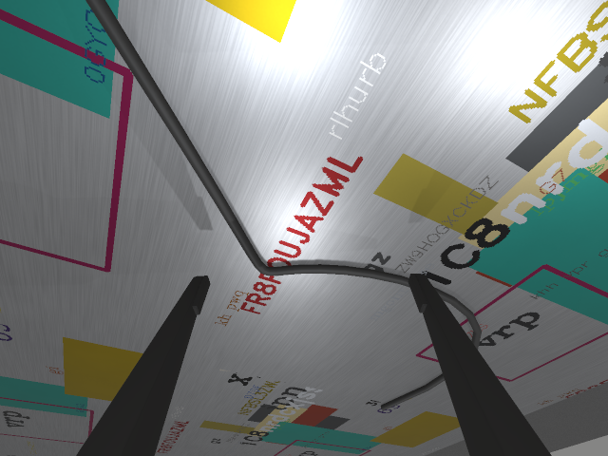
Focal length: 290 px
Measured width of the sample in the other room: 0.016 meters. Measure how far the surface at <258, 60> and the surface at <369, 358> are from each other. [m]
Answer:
0.218 meters
